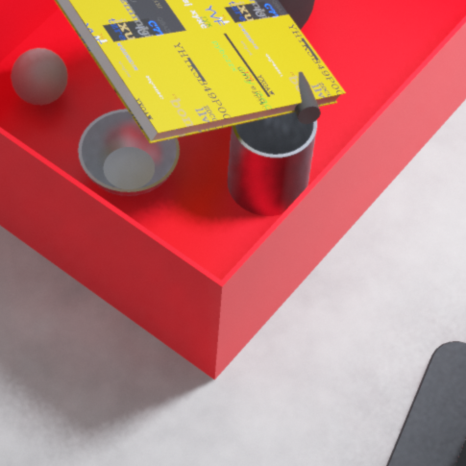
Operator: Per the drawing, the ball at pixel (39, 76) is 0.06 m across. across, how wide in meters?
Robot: 0.06 m
